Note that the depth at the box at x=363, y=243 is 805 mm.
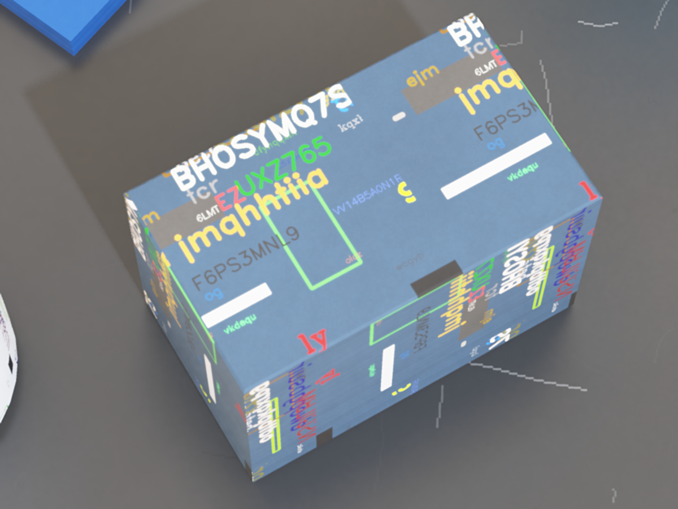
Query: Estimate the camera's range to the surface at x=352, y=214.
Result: The depth is 810 mm.
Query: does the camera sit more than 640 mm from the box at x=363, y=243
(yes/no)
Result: yes
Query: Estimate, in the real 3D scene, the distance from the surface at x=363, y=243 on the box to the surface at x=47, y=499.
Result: It comes to 179 mm.
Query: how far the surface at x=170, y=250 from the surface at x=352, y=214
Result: It comes to 69 mm.
